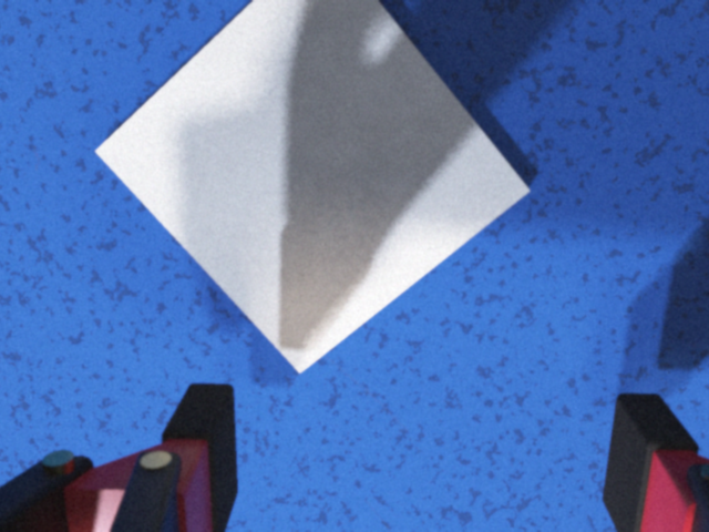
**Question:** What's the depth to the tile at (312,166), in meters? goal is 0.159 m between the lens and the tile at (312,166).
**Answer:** 0.152 m

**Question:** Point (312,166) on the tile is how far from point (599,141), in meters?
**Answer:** 0.061 m

